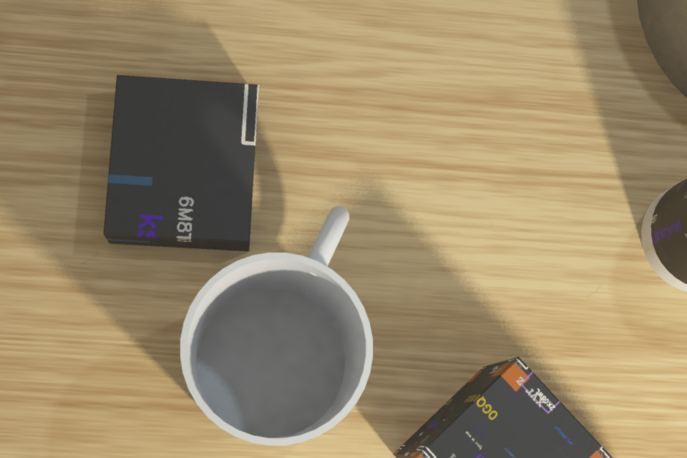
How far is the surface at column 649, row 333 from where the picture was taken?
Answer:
602 millimeters
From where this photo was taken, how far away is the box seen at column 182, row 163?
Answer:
566 millimeters
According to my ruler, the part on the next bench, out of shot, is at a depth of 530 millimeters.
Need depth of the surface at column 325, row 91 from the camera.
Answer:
610 millimeters
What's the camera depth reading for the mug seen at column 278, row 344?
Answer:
578 millimeters
